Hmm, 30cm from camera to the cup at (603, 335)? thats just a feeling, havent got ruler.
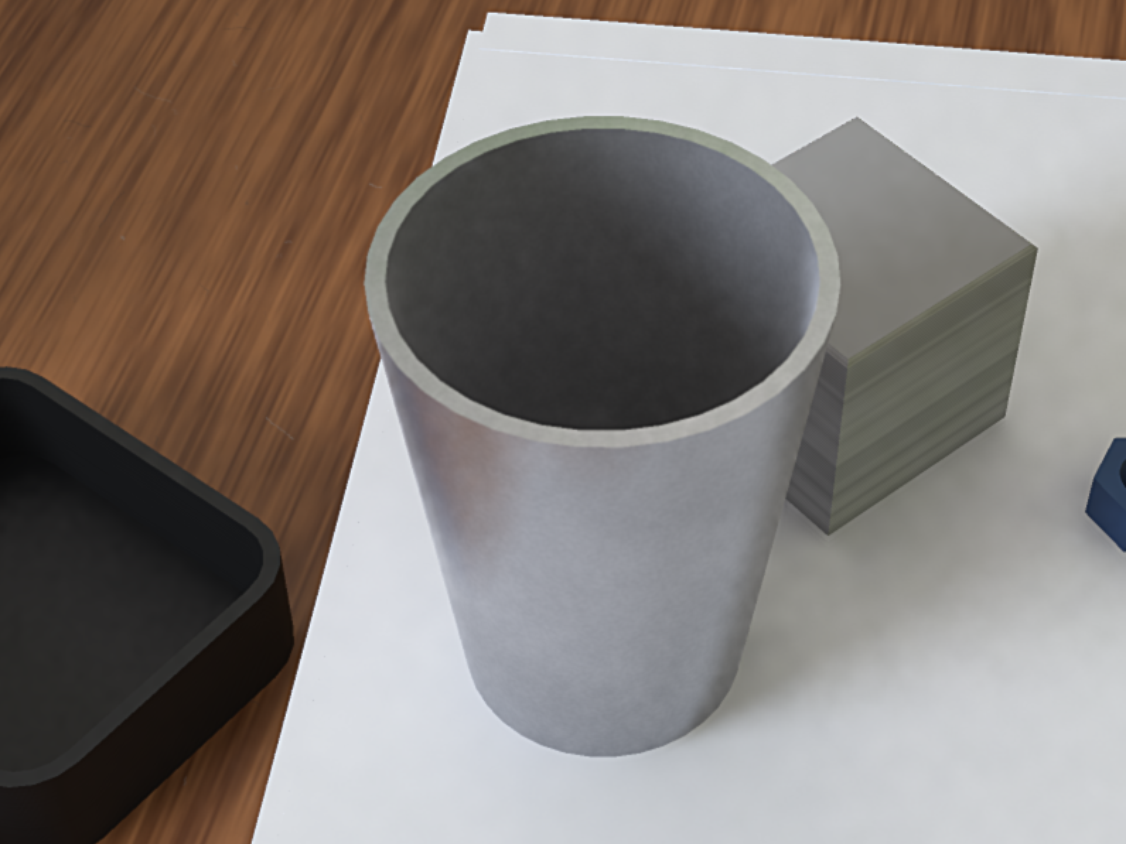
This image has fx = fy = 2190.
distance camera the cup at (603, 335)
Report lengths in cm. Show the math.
Physical size ≈ 10.4 cm
Opposite edges: (556, 118), (720, 702)
Apparent size = √((720 − 556)² + (702 − 118)²) = 607 px
Depth = focal length × physical size / apparent size = 2190 × 10.4 / 607 = 37.5 cm
